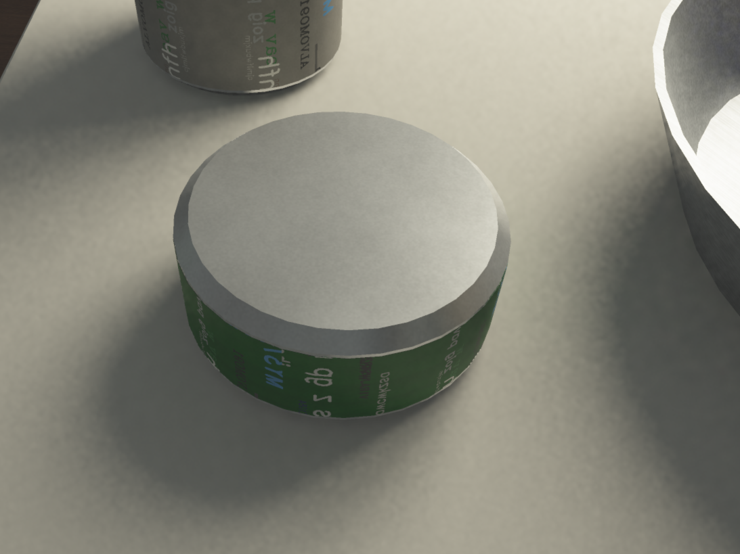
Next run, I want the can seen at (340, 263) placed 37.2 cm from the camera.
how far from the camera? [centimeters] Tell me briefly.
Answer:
18.8 cm.
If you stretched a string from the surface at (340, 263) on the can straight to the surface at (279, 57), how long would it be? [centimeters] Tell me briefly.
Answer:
Around 11.3 cm.
